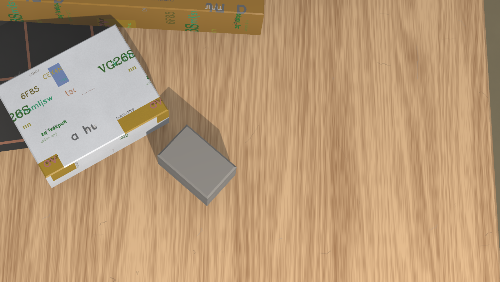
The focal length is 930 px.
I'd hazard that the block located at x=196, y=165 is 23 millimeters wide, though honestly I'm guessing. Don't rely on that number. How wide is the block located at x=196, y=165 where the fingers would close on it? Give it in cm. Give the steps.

Depth ≈ 59.4 cm
Opposite edges: (180, 183), (212, 146)
Size in pixels = √((212 − 180)² + (183 − 146)²) = 49 px
Actual size = depth × size in pixels / focal length = 59.4 × 49 / 930 = 3.1 cm
